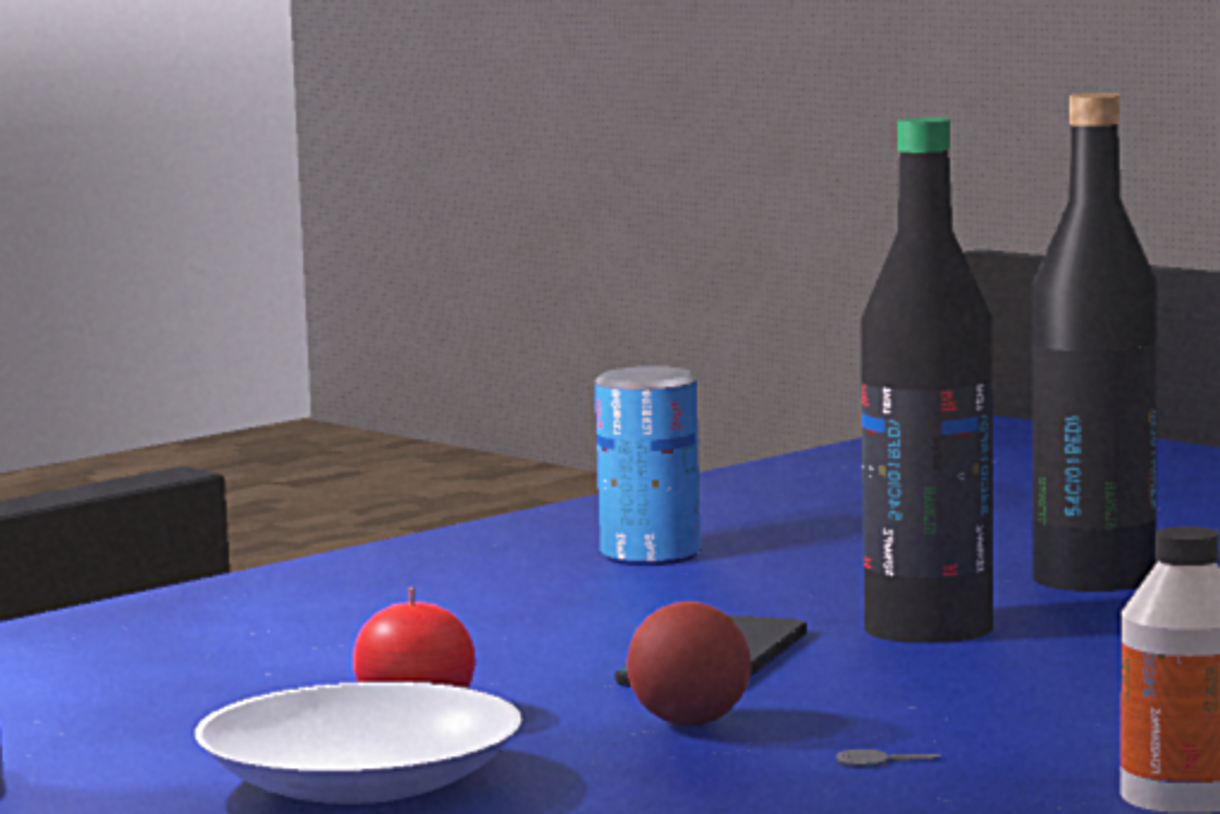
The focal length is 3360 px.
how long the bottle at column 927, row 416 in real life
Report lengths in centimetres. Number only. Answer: 30
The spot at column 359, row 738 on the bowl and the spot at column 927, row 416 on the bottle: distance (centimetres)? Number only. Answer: 40
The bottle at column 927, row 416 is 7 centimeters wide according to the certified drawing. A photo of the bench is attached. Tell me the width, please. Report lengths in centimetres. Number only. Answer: 7
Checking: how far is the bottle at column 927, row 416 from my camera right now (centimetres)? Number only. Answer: 183
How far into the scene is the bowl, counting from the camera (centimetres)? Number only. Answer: 168
